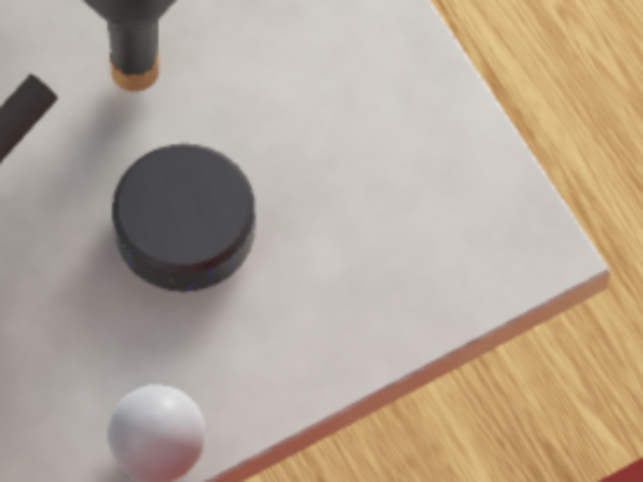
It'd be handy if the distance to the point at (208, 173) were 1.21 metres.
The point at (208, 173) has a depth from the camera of 2.05 metres.
